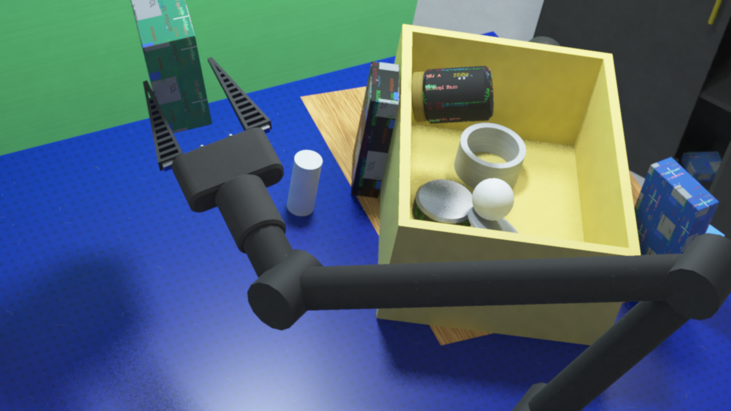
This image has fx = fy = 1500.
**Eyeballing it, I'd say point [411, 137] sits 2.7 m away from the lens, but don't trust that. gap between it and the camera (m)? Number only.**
2.18

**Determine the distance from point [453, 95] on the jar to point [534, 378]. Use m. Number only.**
0.39

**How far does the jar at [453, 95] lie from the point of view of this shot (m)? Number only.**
1.97

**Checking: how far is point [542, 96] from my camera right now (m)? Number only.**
2.16

